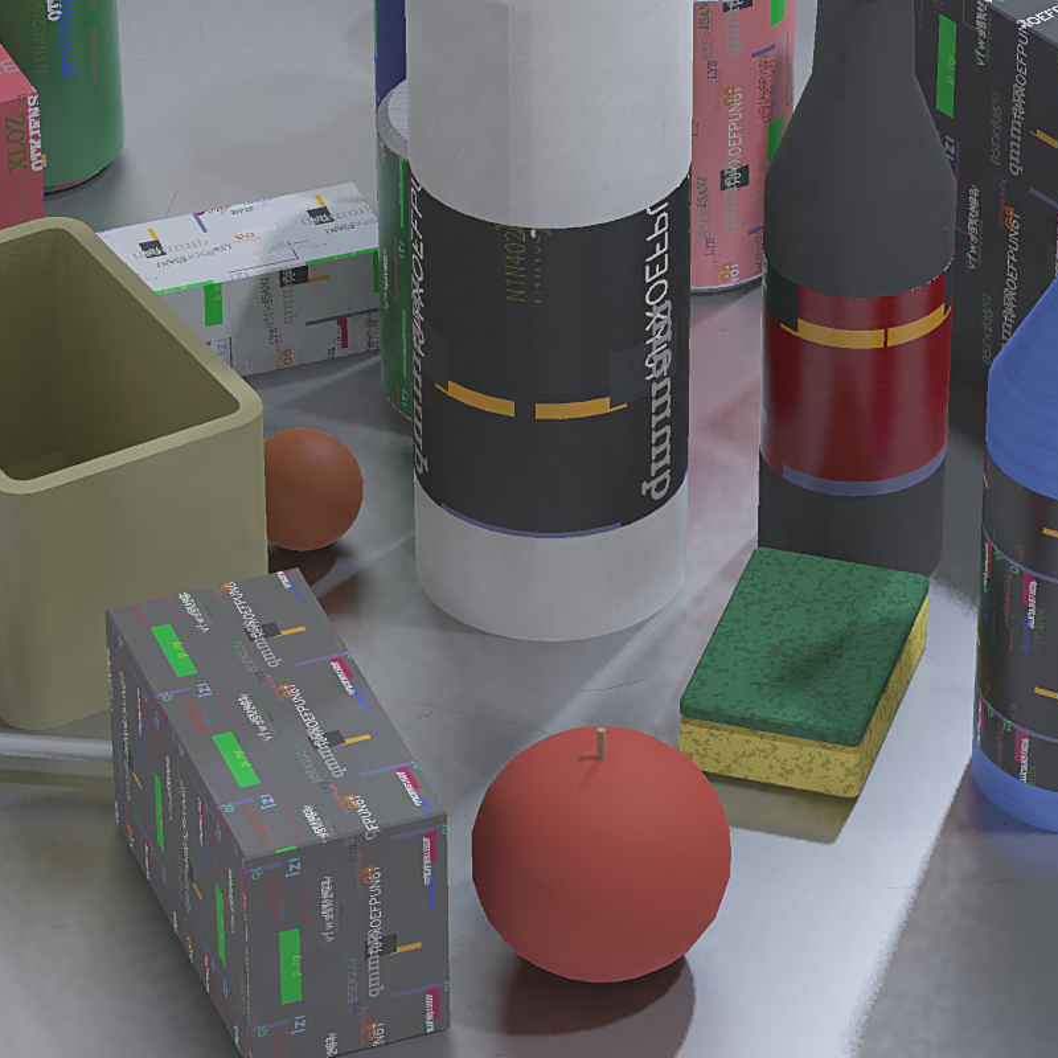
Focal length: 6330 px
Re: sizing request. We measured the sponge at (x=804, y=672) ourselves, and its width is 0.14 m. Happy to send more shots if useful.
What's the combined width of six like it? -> Going by the figure you gave, it's 0.84 m.
